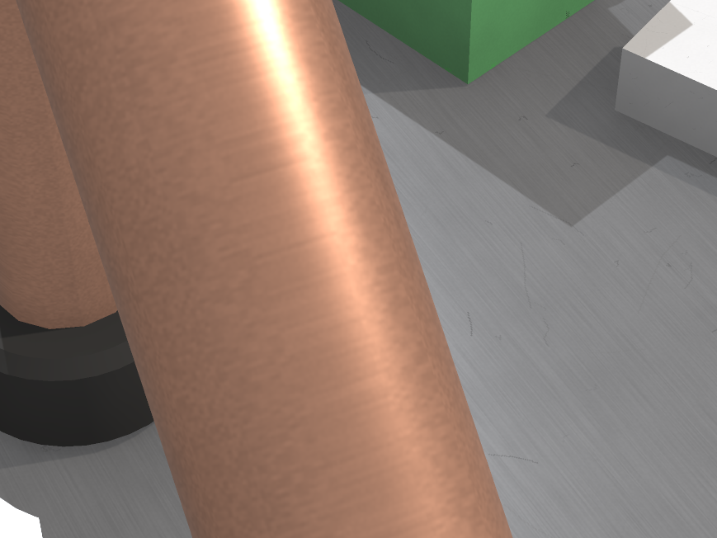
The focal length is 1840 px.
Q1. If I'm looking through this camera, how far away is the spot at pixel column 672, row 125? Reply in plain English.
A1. Somewhere near 57.4 cm.

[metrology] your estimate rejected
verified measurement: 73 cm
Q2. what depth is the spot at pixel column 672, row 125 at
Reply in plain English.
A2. That's 73 cm.

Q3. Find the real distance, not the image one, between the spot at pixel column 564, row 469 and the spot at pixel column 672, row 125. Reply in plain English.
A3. I get 17.5 cm.

